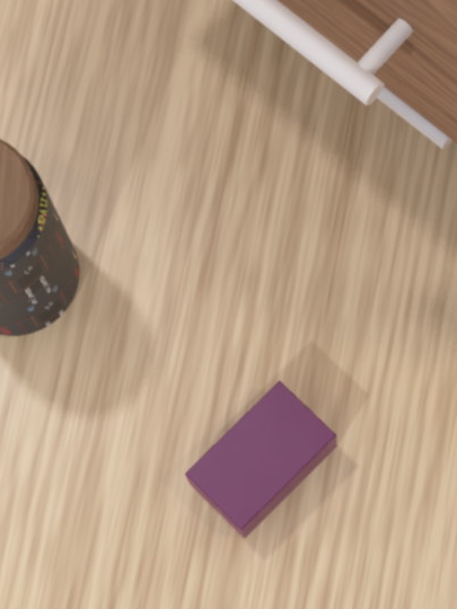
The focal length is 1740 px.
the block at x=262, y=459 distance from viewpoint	87 cm
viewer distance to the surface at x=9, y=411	91 cm
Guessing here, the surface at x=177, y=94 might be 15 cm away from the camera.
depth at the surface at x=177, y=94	96 cm
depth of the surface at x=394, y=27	69 cm
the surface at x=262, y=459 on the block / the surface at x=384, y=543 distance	8 cm
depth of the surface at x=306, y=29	69 cm
